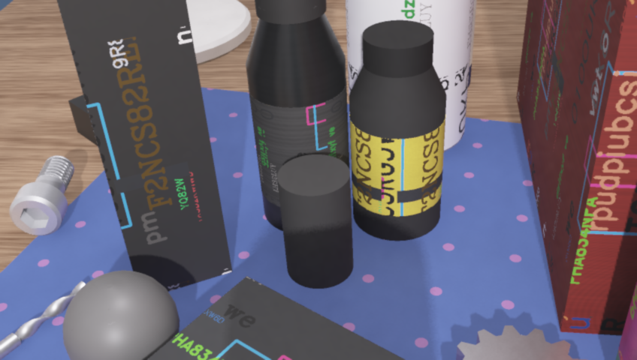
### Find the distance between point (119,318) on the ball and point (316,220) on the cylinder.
8.6 cm

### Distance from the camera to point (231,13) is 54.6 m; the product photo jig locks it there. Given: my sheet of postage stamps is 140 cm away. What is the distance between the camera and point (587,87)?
24.8 cm

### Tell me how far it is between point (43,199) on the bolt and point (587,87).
24.8 cm

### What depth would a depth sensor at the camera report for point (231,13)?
Roughly 54.6 cm. The 54.6 m figure must have the wrong number or unit.

